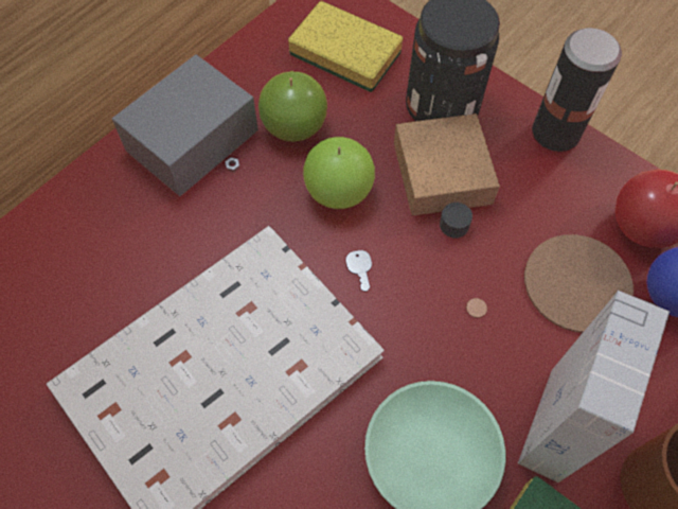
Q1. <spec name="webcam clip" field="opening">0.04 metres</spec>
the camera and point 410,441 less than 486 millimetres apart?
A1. no

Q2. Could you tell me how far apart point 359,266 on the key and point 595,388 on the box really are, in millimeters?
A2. 288

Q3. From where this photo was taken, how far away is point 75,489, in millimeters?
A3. 616

